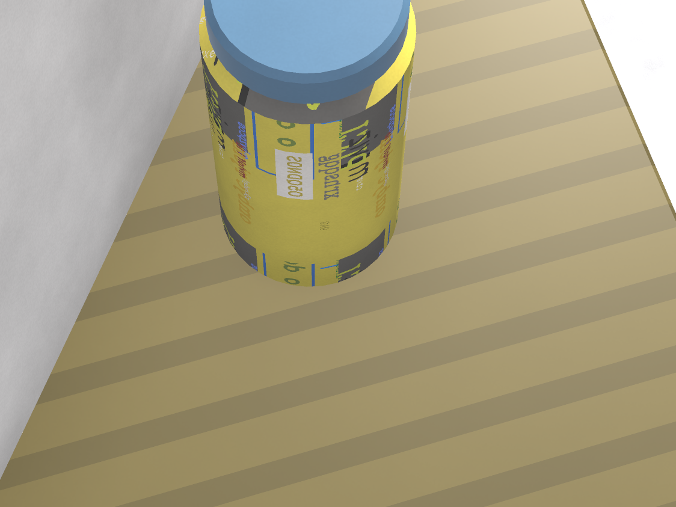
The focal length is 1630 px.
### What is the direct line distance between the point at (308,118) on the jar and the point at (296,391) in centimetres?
12.7 centimeters

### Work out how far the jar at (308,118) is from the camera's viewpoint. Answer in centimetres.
45.5 centimeters

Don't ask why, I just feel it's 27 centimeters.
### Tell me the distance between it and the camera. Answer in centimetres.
45.5 centimeters

